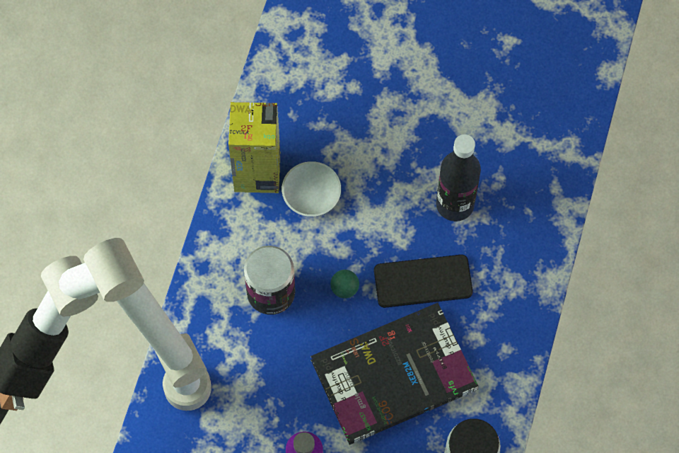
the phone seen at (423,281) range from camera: 2.97 m
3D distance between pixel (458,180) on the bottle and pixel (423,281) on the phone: 0.18 m
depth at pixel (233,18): 4.15 m
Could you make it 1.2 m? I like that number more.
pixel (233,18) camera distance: 4.15 m
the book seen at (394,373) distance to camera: 2.91 m
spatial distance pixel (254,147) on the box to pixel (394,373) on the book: 0.4 m
